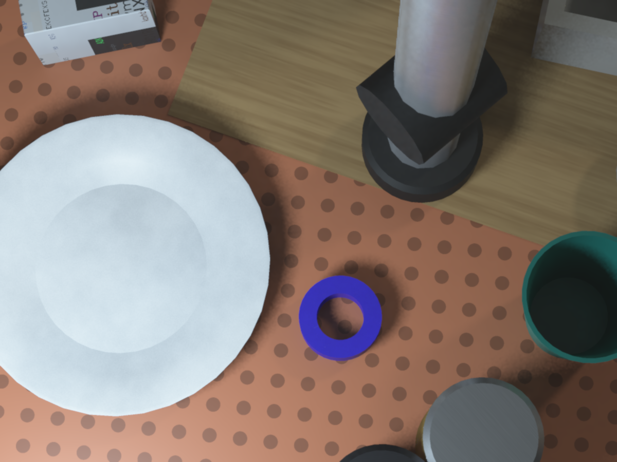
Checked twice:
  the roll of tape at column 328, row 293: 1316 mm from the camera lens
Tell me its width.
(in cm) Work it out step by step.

Distance = 131.6 cm (given)
Opposite edges: (298, 318), (381, 318)
Size in pixels = 381 - 298 = 83 px
Focal length: about 1570 px
True size = distance * size in pixels / focal length = 131.6 * 83 / 1570 = 7.0 cm
